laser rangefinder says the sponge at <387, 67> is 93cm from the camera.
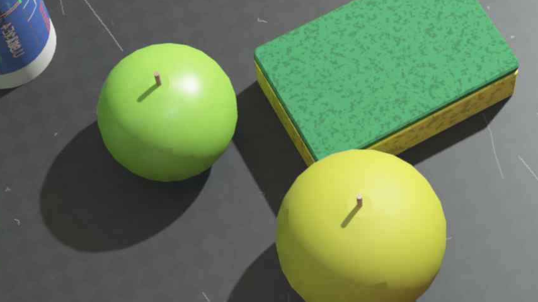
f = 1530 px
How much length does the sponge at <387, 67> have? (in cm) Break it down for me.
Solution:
Distance ≈ 93.0 cm (your figure)
Edge pixels: (282, 122), (491, 20)
Apparent size = √((491 − 282)² + (122 − 20)²) = 233 px
Real size = distance × apparent size ÷ focal length = 93.0 × 233 ÷ 1530 = 14.2 cm
